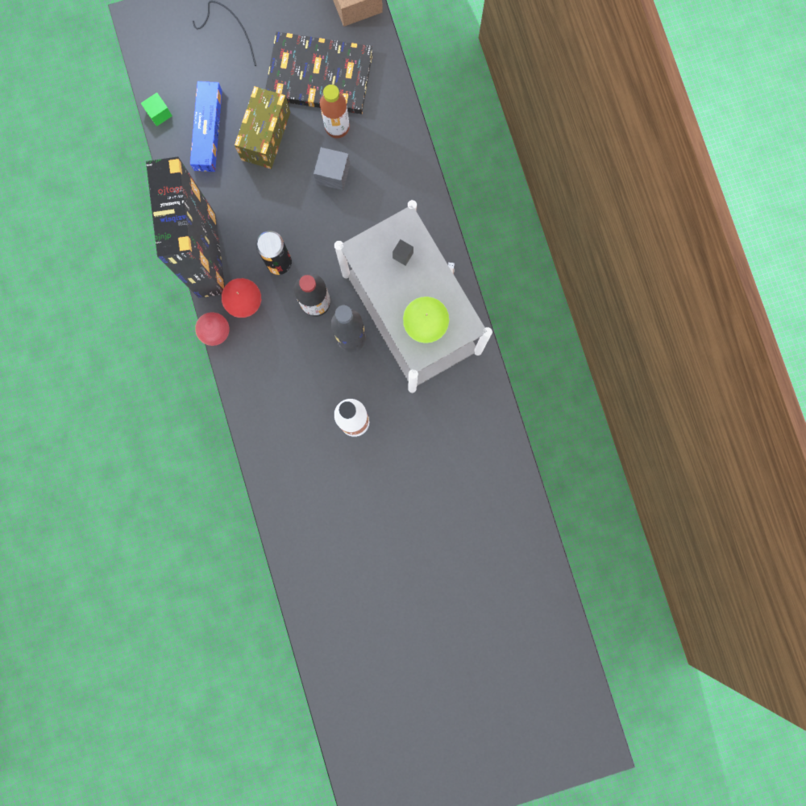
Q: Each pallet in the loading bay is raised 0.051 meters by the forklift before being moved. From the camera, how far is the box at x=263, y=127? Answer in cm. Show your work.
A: True span ≈ 8.4 cm
Opposite edges: (242, 120), (282, 134)
Span in pixels = √((282 − 242)² + (134 − 120)²) = 42 px
Focal length ≈ 880 px
Distance from the camera = focal length × true span / span in pixels = 880 × 8.4 / 42 = 176.0 cm
